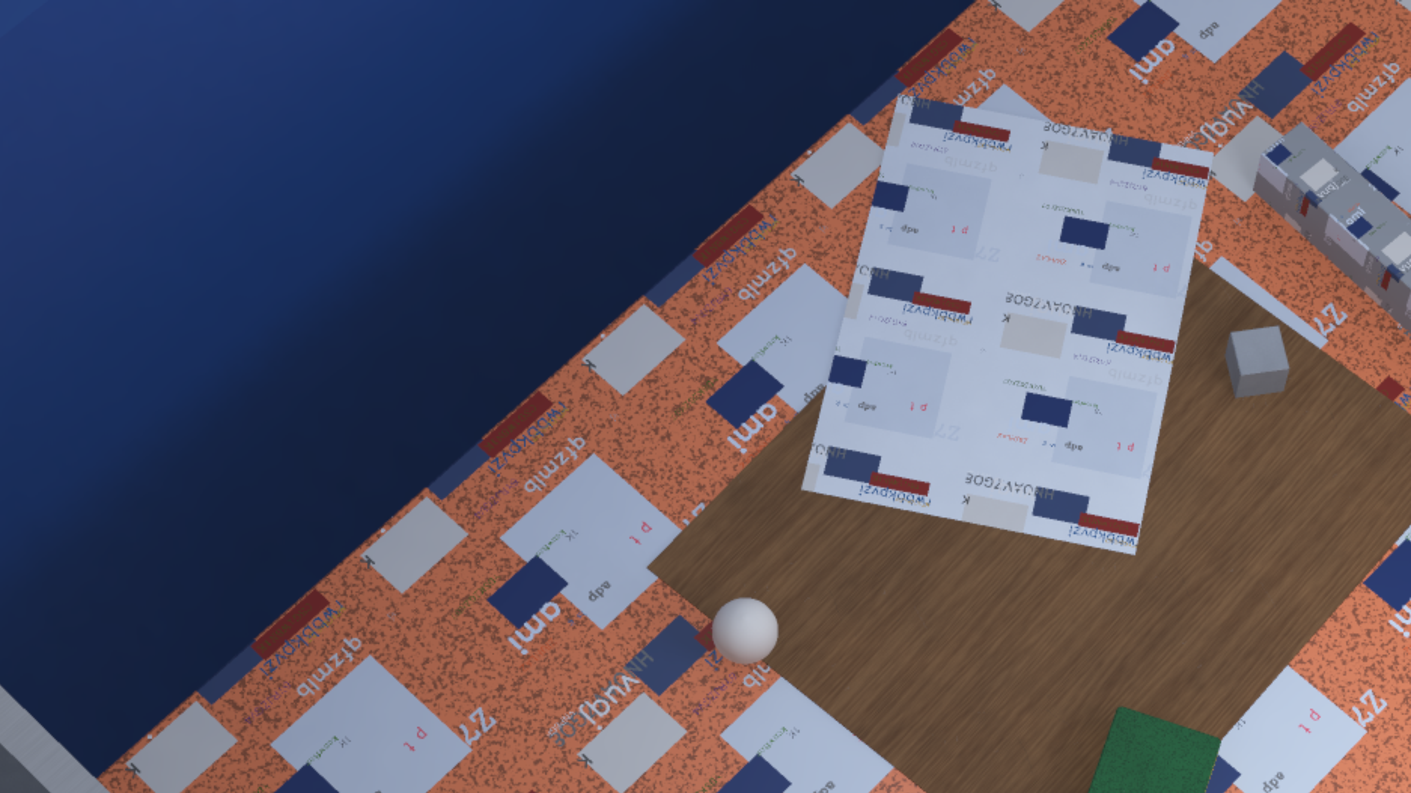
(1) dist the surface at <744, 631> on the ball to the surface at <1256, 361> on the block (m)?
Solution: Somewhere around 0.37 m.
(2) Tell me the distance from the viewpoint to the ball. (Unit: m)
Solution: The camera is 1.98 m from the ball.
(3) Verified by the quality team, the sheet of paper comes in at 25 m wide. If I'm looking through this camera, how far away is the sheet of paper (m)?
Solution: 2.11 m, roughly.
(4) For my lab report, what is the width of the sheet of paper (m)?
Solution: About 0.21 m, going by the photo. Is 25 m a typo?
